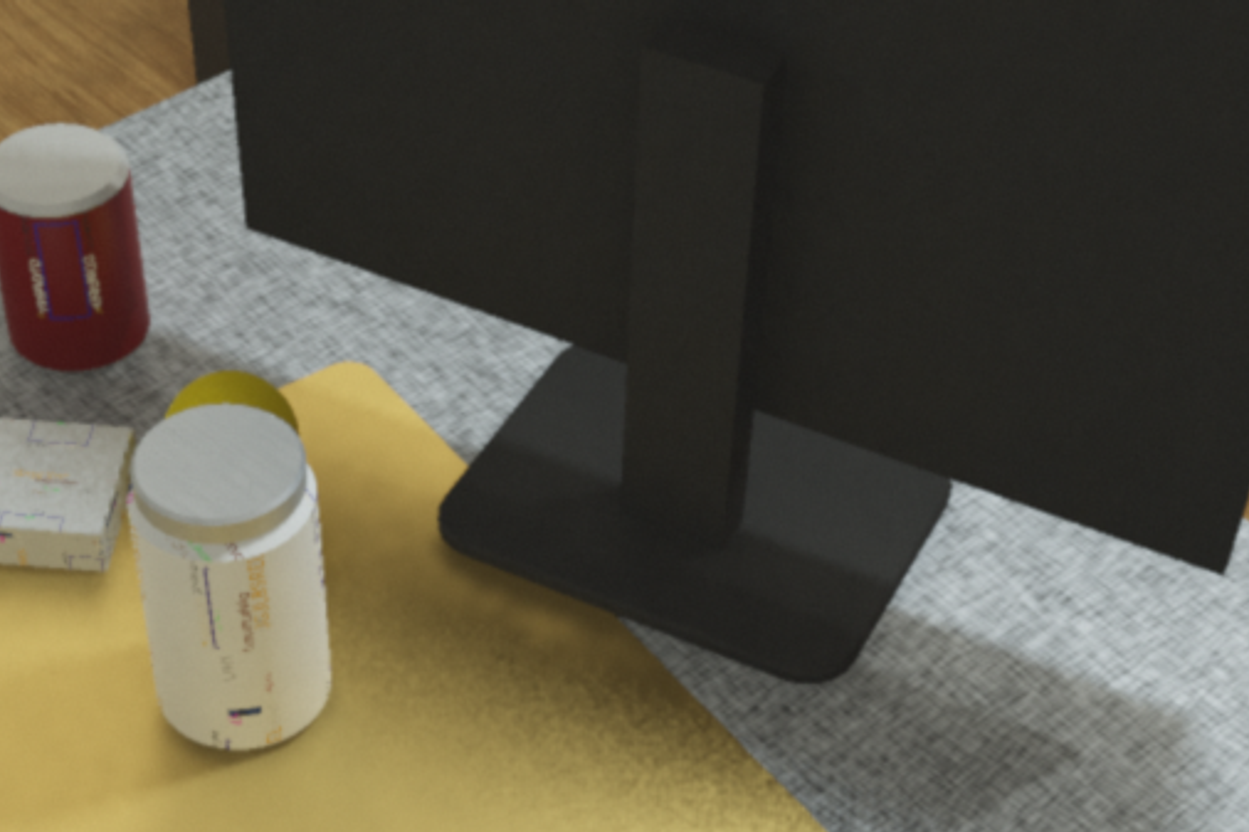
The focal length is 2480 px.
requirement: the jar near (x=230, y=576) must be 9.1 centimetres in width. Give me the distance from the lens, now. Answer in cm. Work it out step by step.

Physical size: about 7.7 cm
Edge pixels: (142, 589), (322, 563)
Size in pixels = sqrt((322 - 142)^2 + (589 - 563)^2) = 182 px
Distance = focal length * physical size / size in pixels = 2480 * 7.7 / 182 = 104.9 cm
